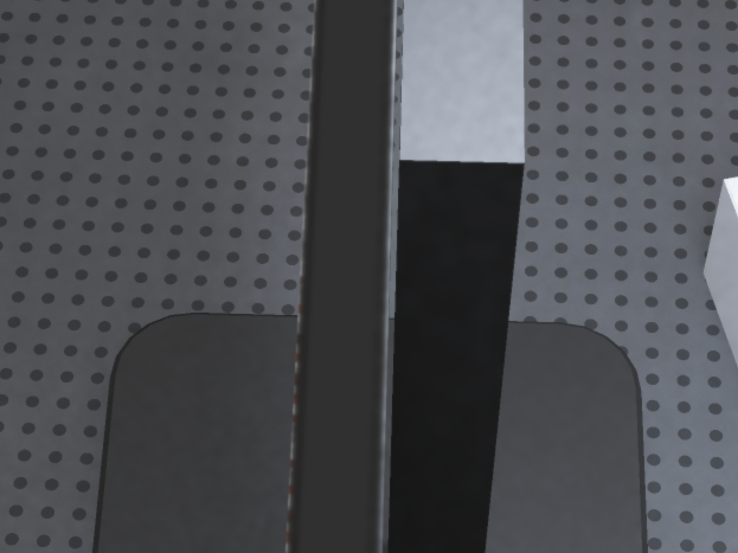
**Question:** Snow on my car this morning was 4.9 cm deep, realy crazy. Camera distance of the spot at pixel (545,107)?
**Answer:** about 84.7 cm

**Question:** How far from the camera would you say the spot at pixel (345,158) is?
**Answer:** about 23.7 cm

